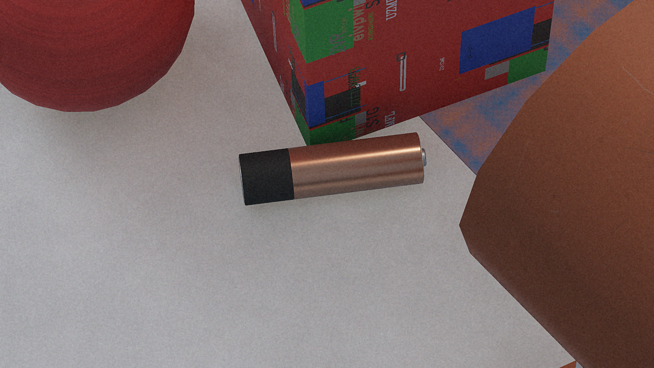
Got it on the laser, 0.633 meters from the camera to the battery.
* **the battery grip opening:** 0.014 meters
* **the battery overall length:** 0.051 meters
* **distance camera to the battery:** 0.633 meters
